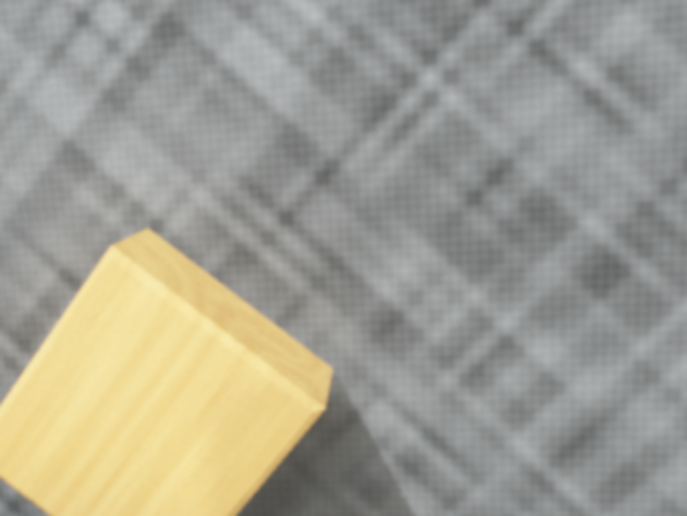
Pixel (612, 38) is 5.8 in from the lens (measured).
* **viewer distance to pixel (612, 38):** 5.8 in
